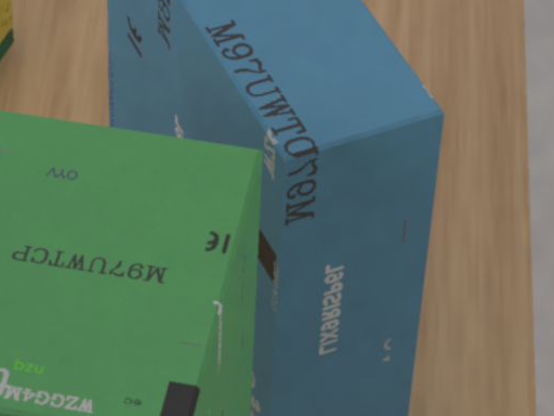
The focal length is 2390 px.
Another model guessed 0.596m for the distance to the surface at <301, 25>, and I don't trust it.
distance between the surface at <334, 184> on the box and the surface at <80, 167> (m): 0.076
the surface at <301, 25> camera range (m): 0.523
